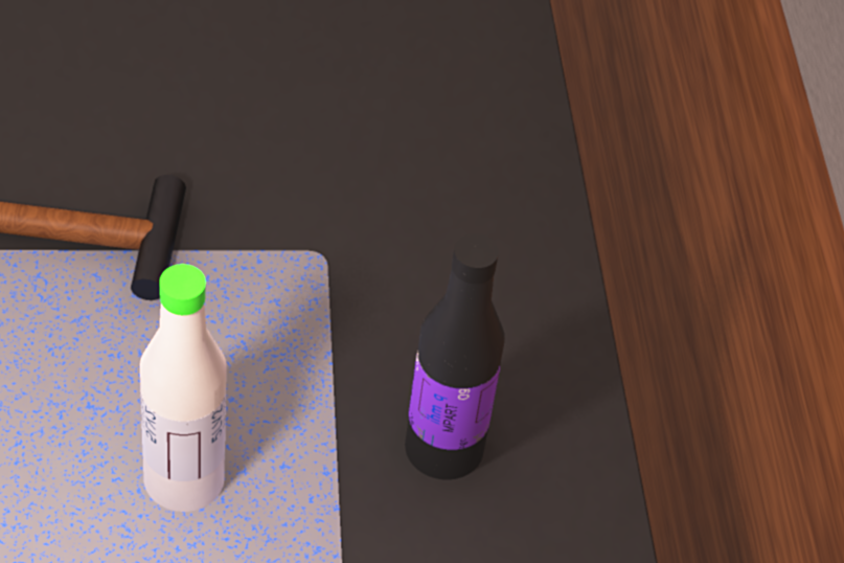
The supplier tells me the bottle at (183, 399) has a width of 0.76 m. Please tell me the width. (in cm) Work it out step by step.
0.76 m can't be right, so I'll go by the picture.
Depth ~ 150.7 cm
Edge pixels: (141, 388), (225, 388)
Apparent size = 225 - 141 = 84 px
Focal length ~ 2180 px
True size = depth * apparent size / focal length = 150.7 * 84 / 2180 = 5.8 cm
